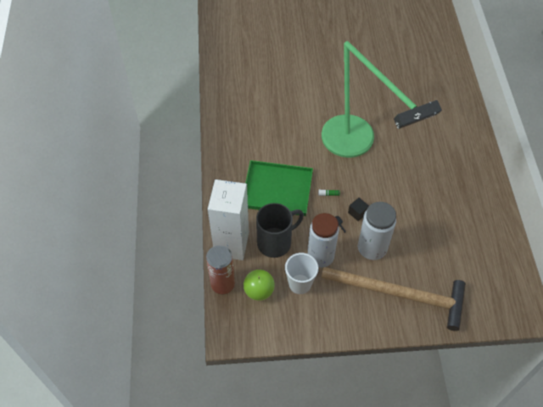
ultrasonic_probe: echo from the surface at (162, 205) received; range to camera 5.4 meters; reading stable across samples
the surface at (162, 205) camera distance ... 5.4 meters.
